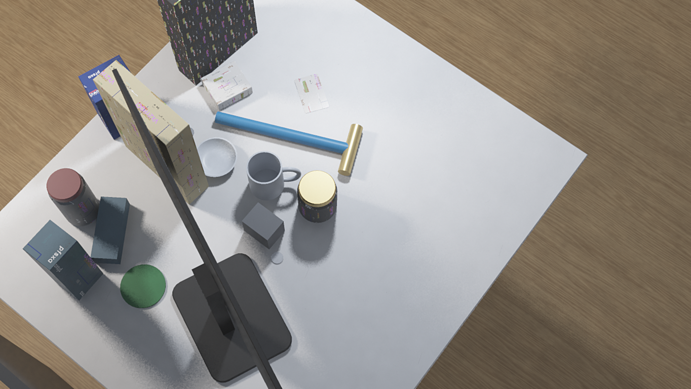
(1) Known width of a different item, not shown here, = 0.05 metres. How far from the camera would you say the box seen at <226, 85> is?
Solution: Depth: 1.89 metres.
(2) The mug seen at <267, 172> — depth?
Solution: Approximately 1.84 metres.
